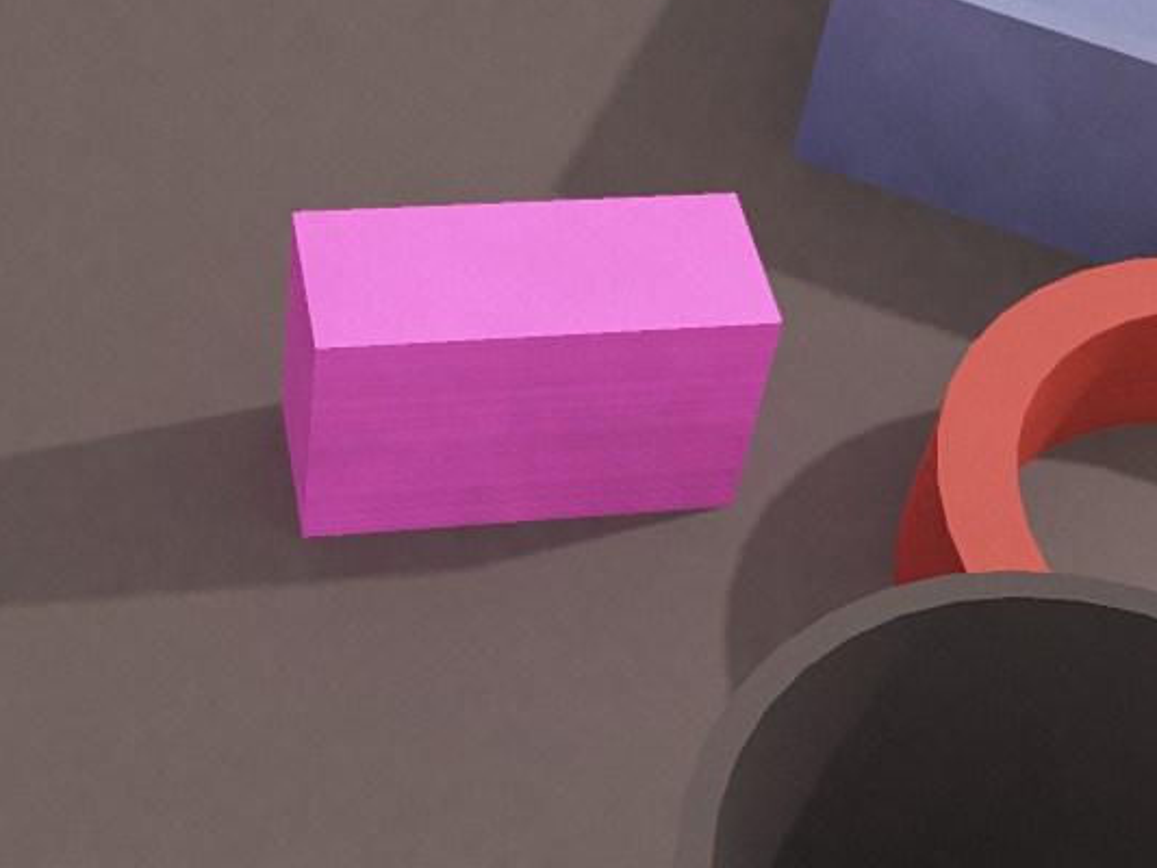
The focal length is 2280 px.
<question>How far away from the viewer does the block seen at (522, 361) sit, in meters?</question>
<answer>0.285 meters.</answer>
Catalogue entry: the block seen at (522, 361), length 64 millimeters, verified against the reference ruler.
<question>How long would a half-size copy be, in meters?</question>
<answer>0.032 meters.</answer>
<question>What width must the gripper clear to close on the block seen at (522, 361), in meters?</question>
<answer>0.043 meters.</answer>
